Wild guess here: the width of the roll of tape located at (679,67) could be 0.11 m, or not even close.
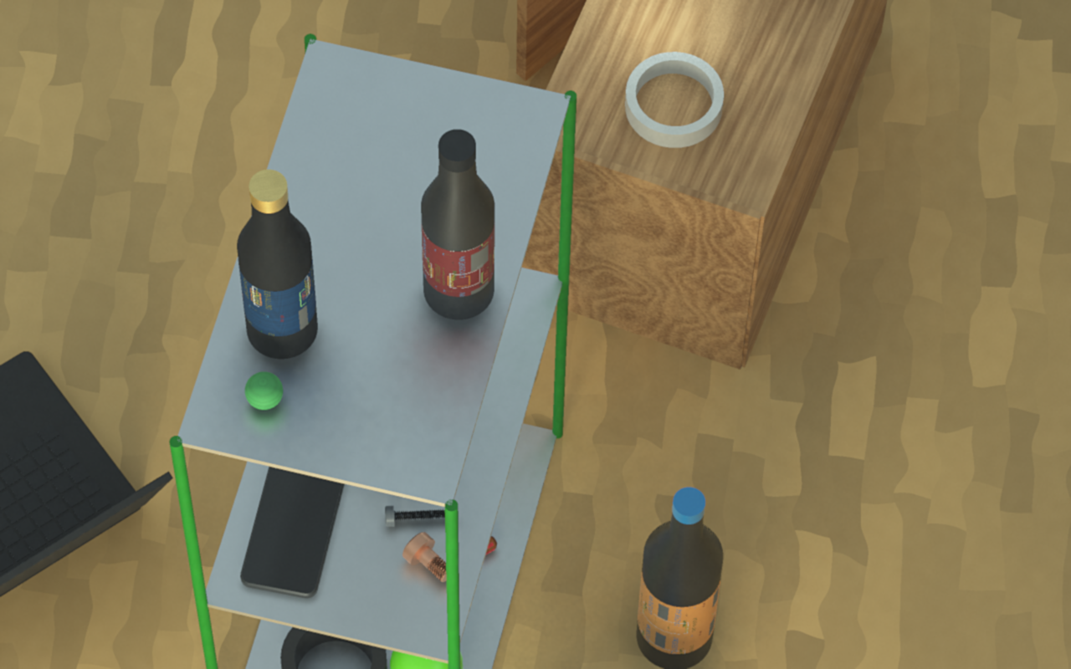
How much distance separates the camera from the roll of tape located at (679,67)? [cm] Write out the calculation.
True size ~ 9.5 cm
Edge pixels: (625, 99), (723, 99)
Apparent size = 723 - 625 = 98 px
Focal length ~ 3720 px
Distance = focal length * true size / apparent size = 3720 * 9.5 / 98 = 360.6 cm
